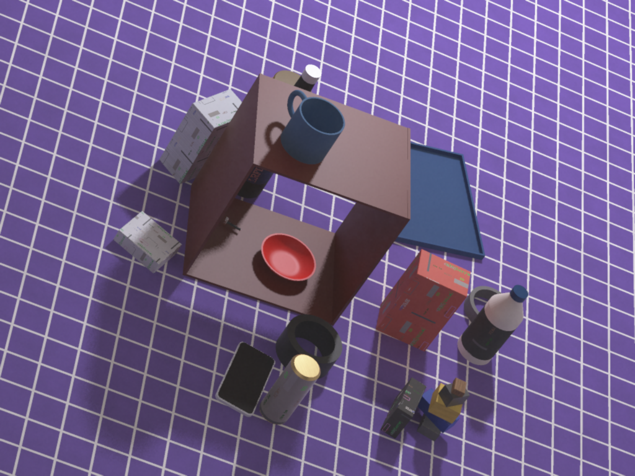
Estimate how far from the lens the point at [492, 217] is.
4.4m
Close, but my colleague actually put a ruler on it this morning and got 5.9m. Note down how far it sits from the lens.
5.9m
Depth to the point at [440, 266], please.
5.35m
